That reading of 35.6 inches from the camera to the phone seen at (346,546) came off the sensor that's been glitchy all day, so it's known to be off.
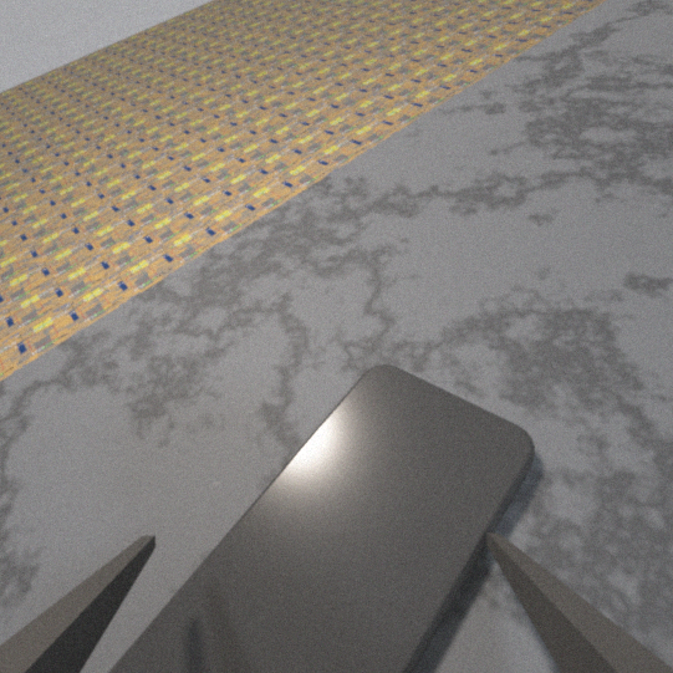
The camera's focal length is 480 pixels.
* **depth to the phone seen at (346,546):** 6.2 inches
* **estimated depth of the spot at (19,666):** 3.4 inches
